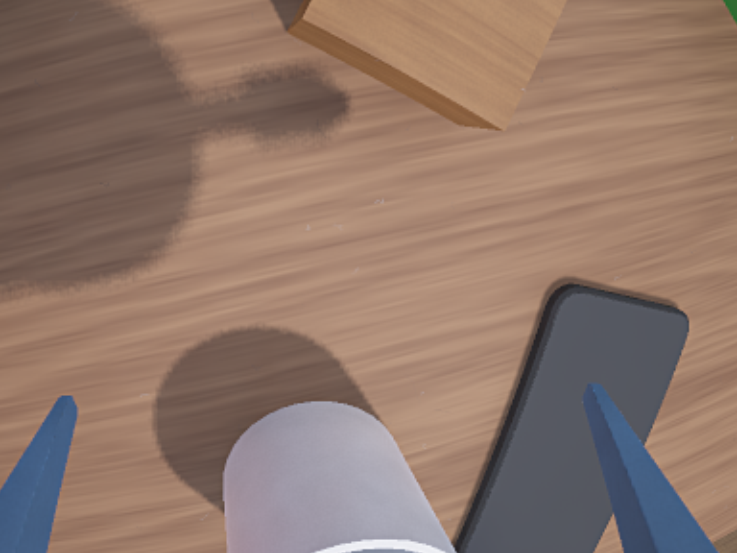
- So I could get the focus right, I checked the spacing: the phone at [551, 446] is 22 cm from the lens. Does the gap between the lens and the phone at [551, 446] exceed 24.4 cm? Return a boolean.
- false
